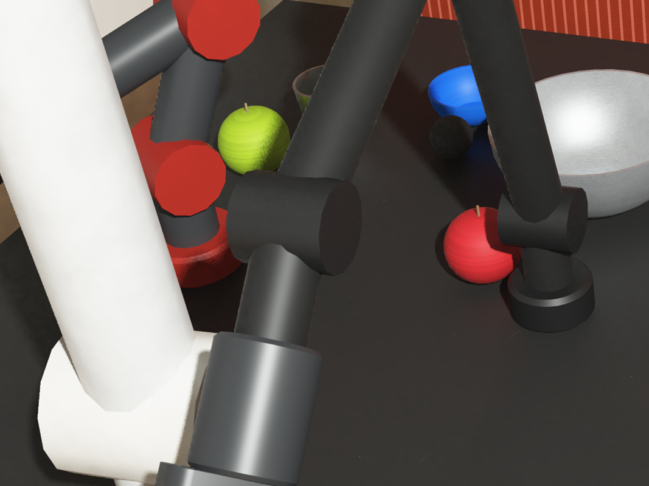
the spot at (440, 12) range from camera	201.5 cm
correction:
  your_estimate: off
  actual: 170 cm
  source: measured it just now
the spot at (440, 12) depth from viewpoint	170 cm
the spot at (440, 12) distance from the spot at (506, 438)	77.9 cm
